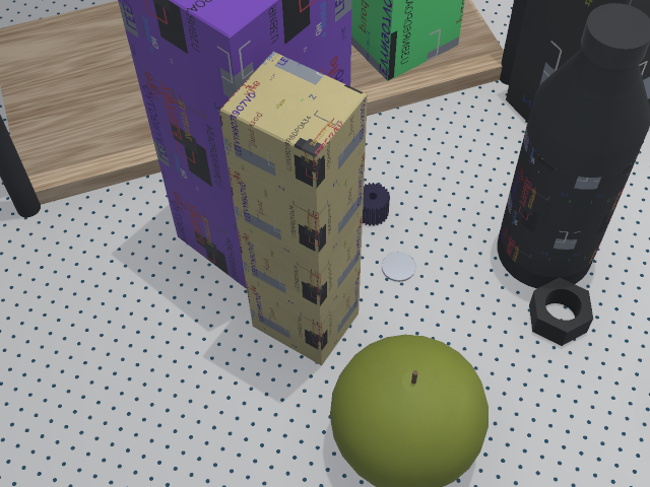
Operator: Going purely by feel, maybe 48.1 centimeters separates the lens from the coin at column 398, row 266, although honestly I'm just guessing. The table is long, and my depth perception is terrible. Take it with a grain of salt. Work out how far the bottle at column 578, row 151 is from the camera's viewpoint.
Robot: around 45.9 centimeters
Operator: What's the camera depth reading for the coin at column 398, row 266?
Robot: around 57.3 centimeters
